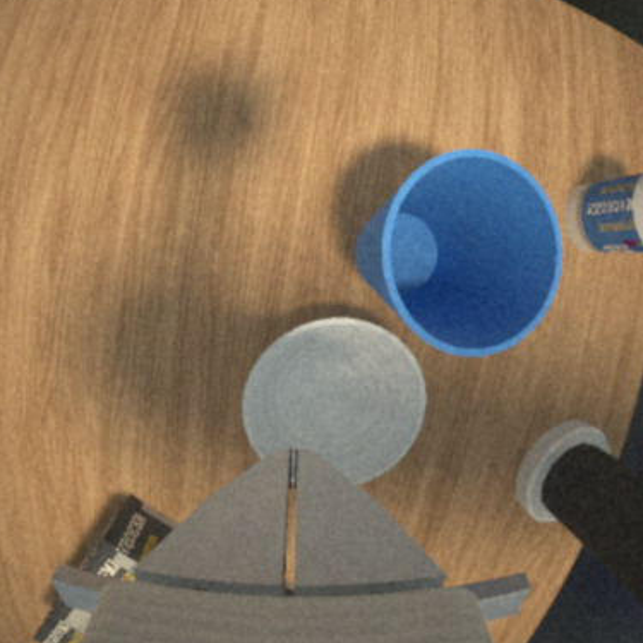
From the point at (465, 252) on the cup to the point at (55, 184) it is 26.6 cm.
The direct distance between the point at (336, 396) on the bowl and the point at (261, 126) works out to 17.9 cm.
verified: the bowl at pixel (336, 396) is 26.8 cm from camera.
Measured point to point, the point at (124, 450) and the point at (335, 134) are 25.8 cm apart.
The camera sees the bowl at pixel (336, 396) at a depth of 26.8 cm.
